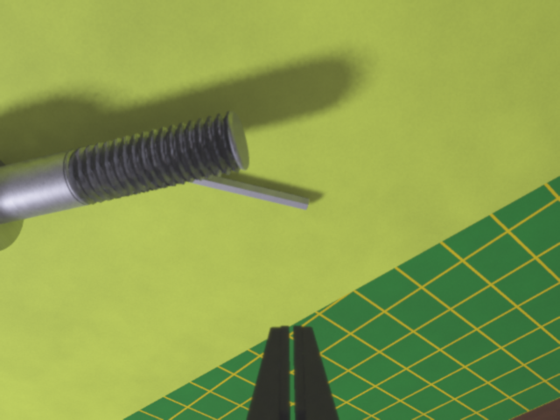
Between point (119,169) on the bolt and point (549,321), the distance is 22 cm.
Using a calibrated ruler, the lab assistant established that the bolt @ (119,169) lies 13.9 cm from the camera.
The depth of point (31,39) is 14.1 cm.
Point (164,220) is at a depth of 18.4 cm.
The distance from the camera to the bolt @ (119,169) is 13.9 cm.
